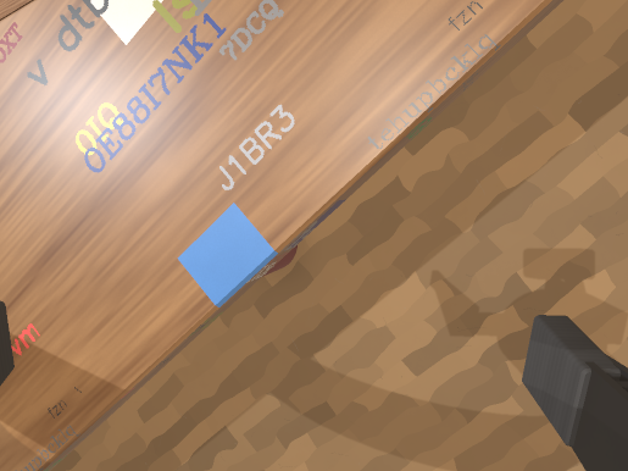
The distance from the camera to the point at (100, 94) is 29 centimeters.
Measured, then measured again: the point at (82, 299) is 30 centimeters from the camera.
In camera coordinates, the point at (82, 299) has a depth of 30 centimeters.
